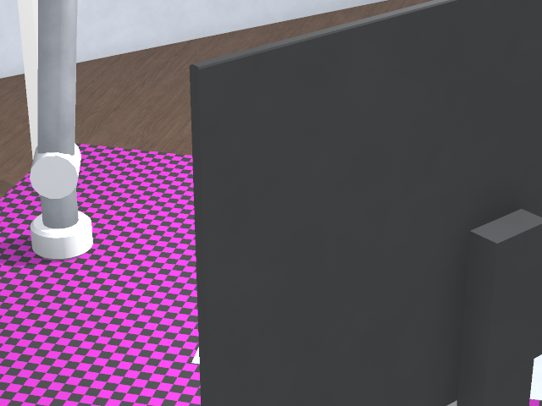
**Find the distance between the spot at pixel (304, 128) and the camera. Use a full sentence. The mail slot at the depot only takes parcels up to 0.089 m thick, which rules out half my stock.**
Seen from the camera, the spot at pixel (304, 128) lies at a depth of 0.721 m.

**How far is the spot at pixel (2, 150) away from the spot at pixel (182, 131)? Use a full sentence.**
The 3D distance between the spot at pixel (2, 150) and the spot at pixel (182, 131) comes to 0.49 m.

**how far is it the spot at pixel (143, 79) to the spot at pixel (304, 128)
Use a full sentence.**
A straight line from the spot at pixel (143, 79) to the spot at pixel (304, 128) would be 3.092 m long.

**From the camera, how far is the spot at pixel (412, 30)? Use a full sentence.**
In camera coordinates, the spot at pixel (412, 30) has a depth of 0.753 m.

